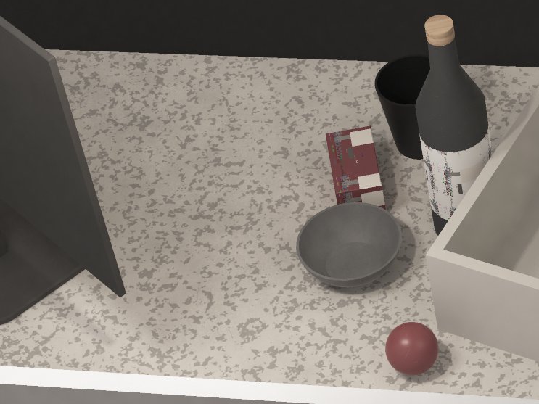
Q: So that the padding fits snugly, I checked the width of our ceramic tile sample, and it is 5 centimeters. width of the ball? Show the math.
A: Depth ≈ 247.0 cm
Edge pixels: (385, 348), (438, 348)
Size in the image = 438 - 385 = 53 px
Focal length ≈ 2340 px
Real size = depth * size in the image / focal length = 247.0 * 53 / 2340 = 5.6 cm
